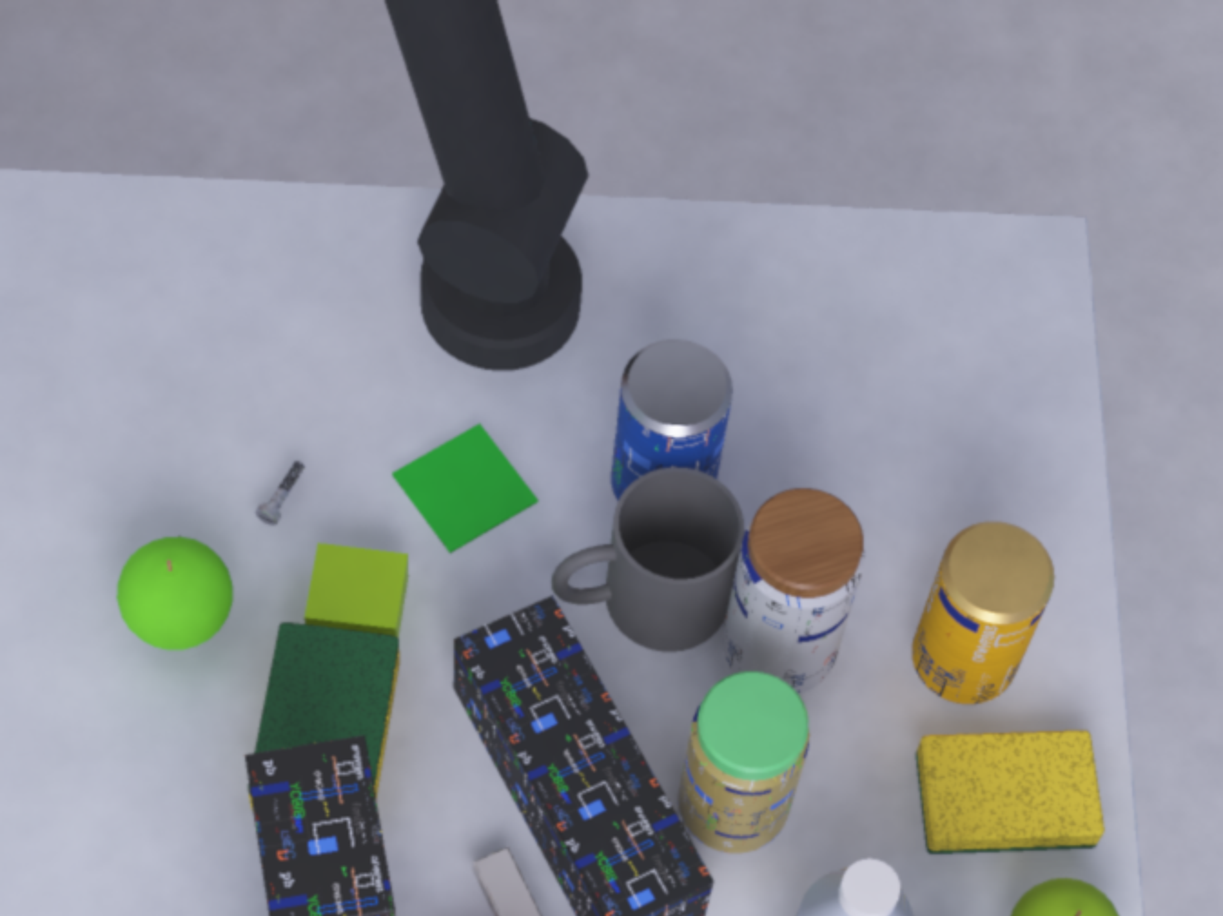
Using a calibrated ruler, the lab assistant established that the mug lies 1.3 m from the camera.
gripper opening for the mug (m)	0.06
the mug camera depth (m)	1.3
